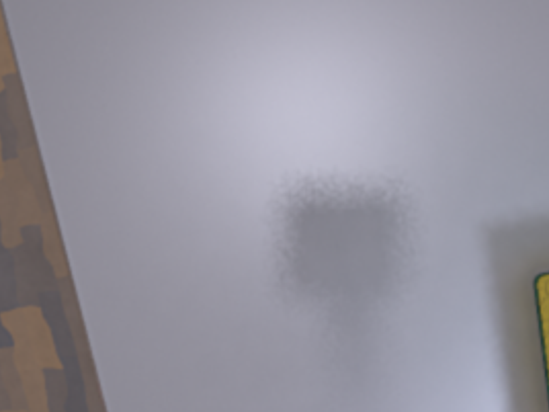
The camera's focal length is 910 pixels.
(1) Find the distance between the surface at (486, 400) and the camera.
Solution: approx. 344 millimeters
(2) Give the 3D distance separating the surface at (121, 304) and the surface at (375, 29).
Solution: approx. 140 millimeters
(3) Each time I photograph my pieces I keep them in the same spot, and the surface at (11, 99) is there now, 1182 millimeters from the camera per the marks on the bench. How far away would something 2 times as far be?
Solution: 2364 millimeters
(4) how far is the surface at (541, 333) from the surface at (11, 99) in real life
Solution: approx. 967 millimeters
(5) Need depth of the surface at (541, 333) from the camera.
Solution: approx. 338 millimeters
